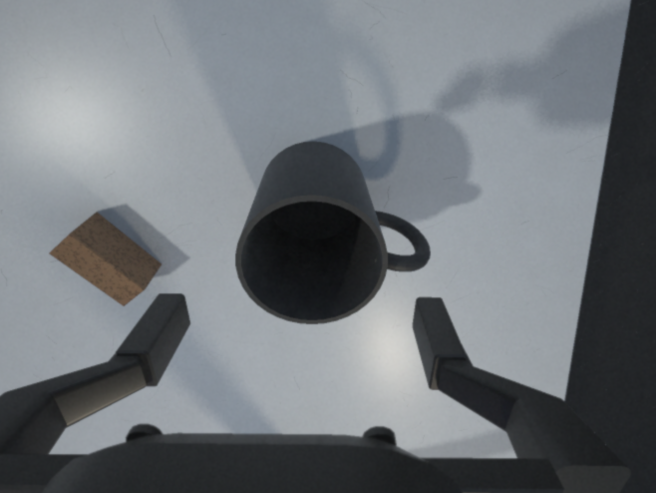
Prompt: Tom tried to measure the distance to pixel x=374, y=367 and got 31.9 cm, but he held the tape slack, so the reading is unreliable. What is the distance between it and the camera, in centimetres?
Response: 37.6 cm.

